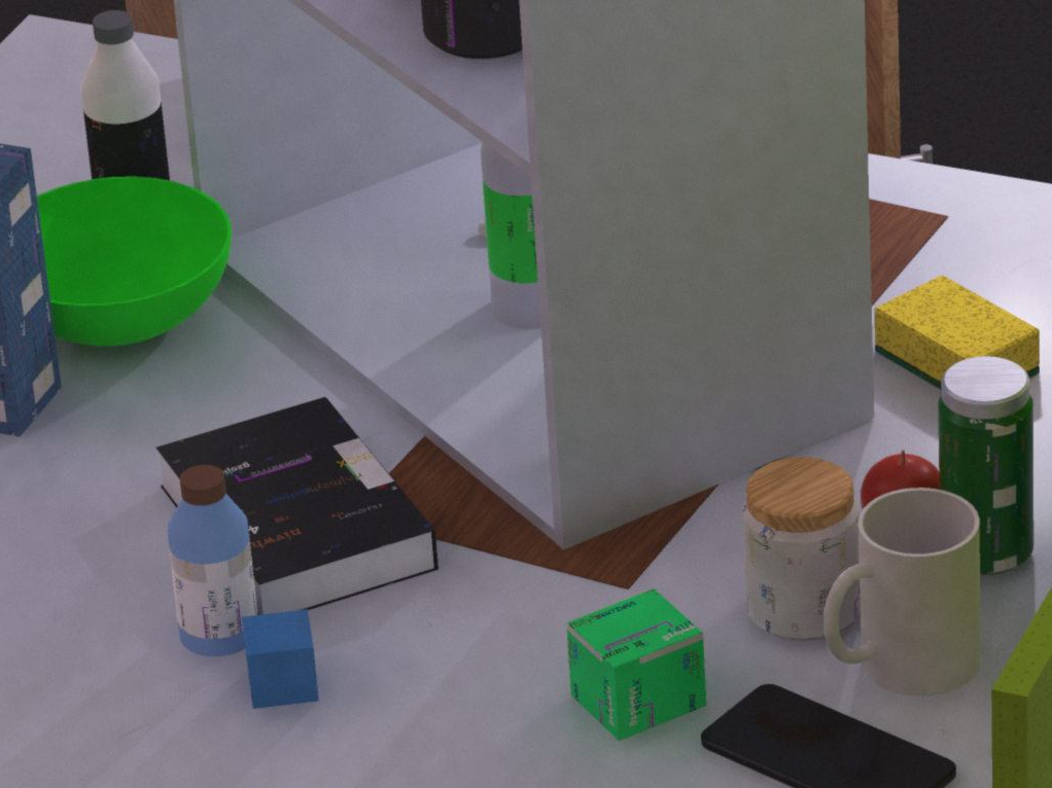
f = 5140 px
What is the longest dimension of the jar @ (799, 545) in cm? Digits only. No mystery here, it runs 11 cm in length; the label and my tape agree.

11

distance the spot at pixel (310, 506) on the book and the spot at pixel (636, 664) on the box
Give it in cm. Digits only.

29

